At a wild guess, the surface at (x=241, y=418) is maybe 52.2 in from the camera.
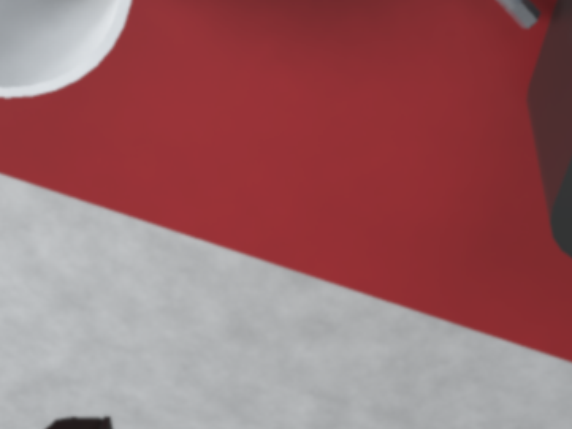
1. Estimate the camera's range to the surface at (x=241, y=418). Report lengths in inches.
~59.1 in
